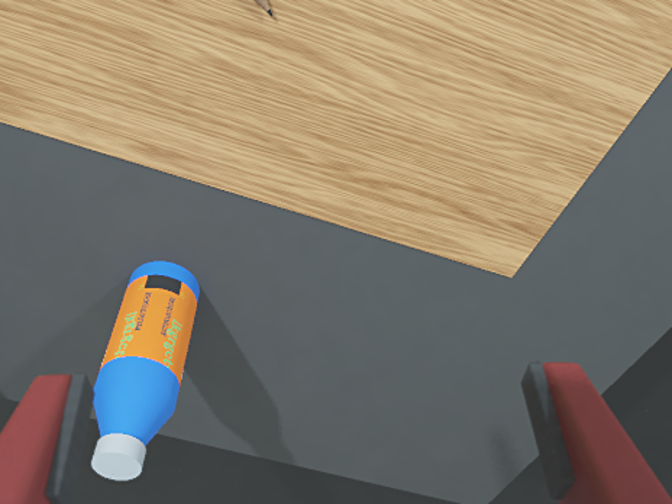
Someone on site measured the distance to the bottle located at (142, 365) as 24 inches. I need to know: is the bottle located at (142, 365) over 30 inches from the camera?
No
